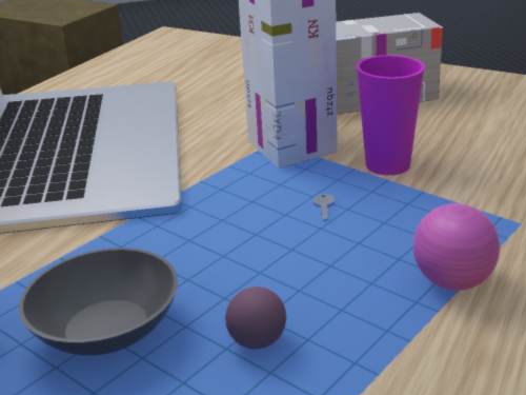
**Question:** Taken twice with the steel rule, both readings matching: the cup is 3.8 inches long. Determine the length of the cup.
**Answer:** 3.8 inches

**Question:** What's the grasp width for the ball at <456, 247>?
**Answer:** 2 inches

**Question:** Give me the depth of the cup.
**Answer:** 22.5 inches

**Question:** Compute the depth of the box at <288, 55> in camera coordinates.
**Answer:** 22.8 inches

